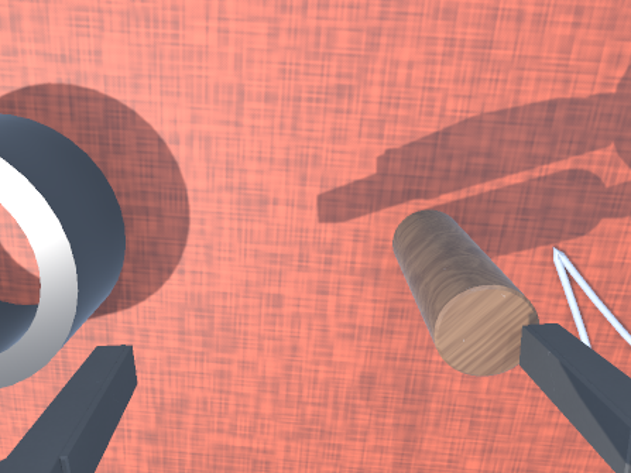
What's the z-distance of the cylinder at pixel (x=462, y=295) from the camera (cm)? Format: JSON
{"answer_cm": 14.1}

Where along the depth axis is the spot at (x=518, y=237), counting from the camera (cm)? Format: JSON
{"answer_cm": 21.9}

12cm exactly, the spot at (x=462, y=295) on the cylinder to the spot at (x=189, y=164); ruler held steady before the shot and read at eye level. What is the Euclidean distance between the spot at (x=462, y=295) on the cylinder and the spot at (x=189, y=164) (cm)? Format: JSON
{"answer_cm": 12}

